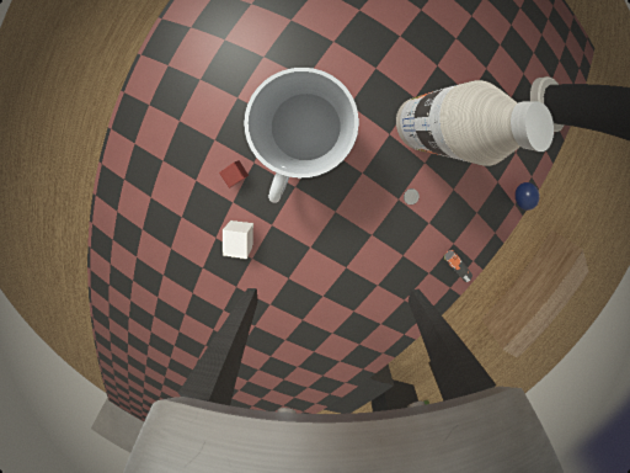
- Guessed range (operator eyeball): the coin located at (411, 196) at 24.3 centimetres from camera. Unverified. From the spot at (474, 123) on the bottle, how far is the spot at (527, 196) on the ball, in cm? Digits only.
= 23.7
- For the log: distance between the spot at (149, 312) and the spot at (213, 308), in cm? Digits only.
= 15.4
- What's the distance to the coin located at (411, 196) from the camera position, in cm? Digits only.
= 29.2
